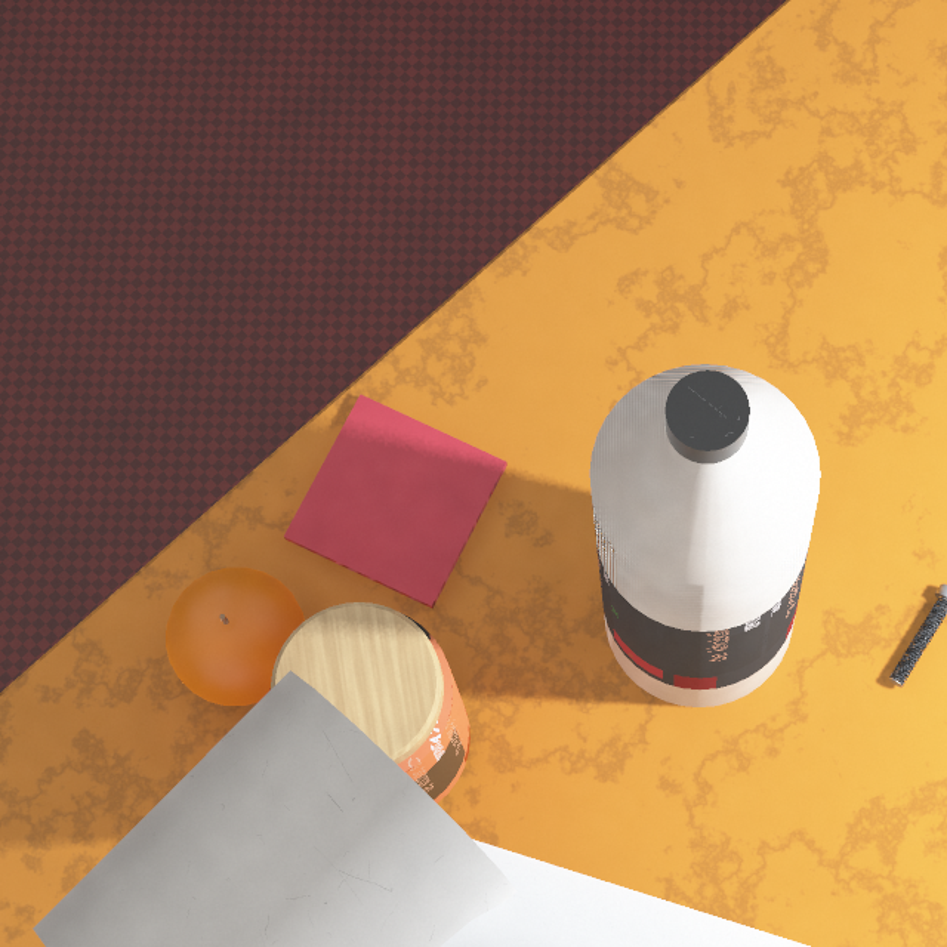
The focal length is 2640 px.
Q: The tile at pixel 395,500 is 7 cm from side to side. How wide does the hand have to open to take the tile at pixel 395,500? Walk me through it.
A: True size = 7.0 cm (given)
No estimate is needed, so the answer is 7.0 cm.
